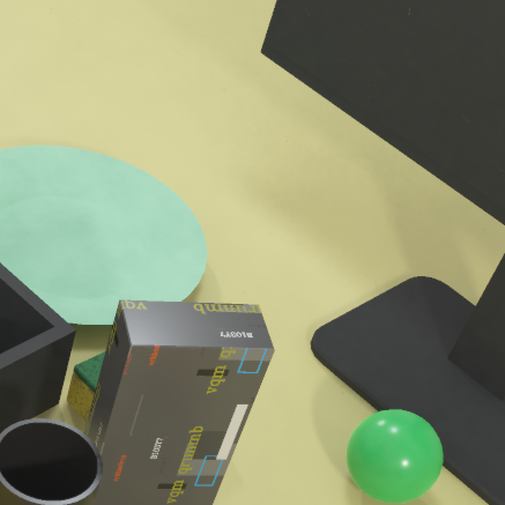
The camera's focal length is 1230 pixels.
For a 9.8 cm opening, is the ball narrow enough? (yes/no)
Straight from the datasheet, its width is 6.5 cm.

Yes

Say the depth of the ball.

83.6 cm.

